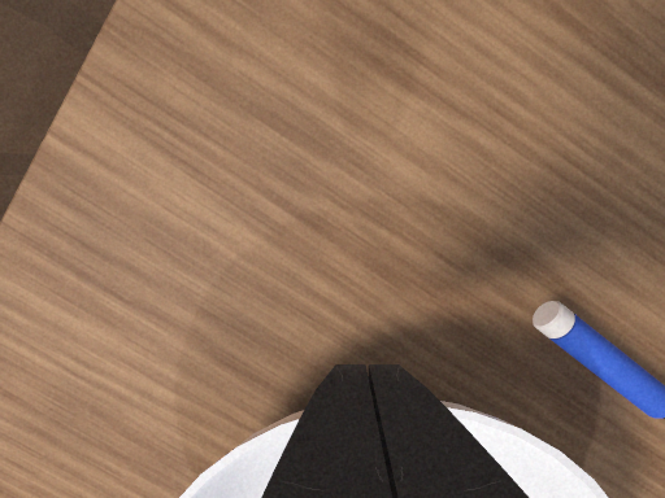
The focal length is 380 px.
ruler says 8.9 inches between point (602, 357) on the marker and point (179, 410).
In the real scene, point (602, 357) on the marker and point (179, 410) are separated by 8.9 inches, point to point.
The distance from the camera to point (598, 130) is 7.5 inches.
